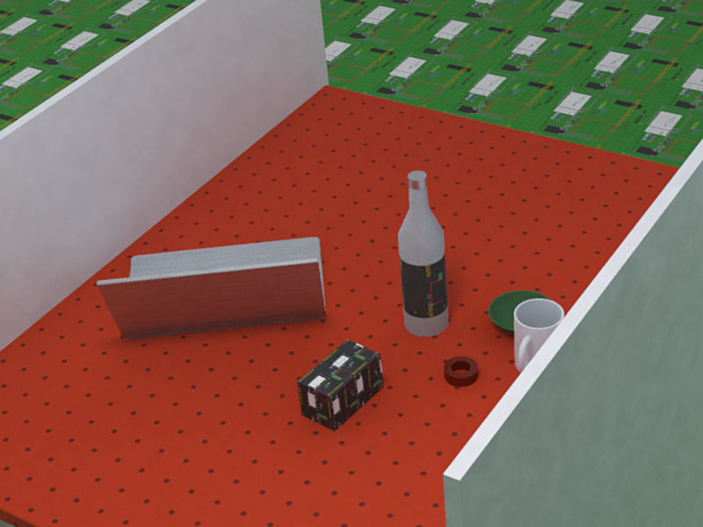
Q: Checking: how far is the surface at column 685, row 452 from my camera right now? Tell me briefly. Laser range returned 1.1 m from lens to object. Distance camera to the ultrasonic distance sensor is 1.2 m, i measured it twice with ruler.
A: The camera is separated from the surface at column 685, row 452 by 1.1 m.
